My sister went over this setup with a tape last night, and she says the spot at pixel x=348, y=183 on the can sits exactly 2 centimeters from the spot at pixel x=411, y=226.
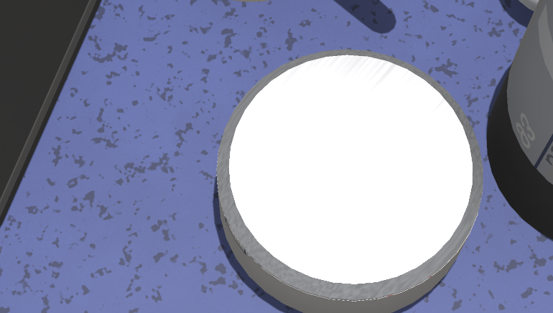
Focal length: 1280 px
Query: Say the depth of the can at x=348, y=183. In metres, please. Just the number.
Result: 0.336
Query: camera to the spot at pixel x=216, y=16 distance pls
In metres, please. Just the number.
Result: 0.386
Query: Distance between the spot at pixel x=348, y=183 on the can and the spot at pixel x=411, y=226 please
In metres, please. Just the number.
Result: 0.02
